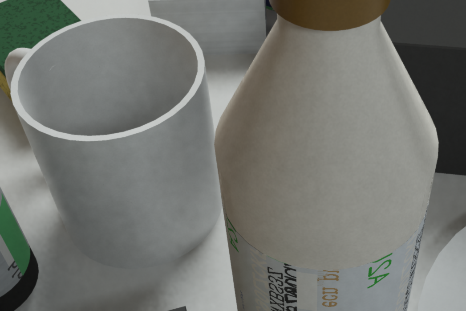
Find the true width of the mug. 8.2 cm
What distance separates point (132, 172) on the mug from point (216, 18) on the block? 17.1 cm
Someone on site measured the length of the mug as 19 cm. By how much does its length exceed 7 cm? 12 cm
